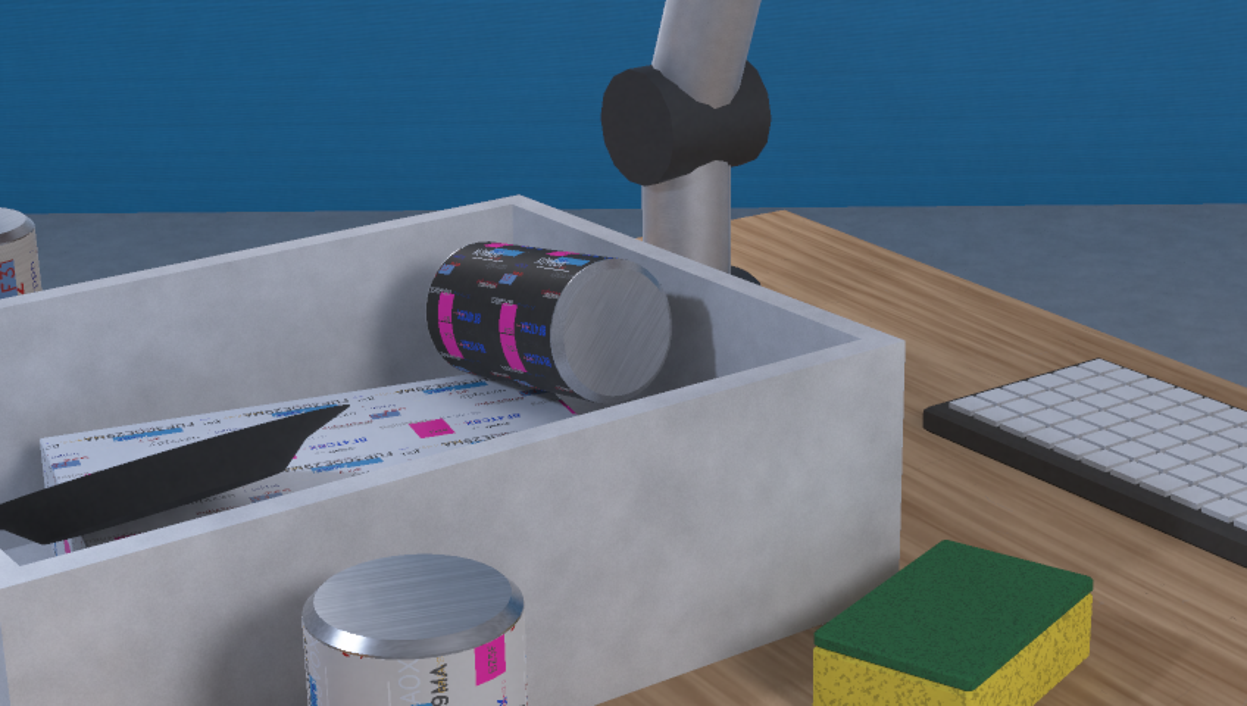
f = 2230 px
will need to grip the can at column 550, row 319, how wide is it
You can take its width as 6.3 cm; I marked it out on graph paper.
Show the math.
True span = 6.3 cm (as stated)
So the width is 6.3 cm.
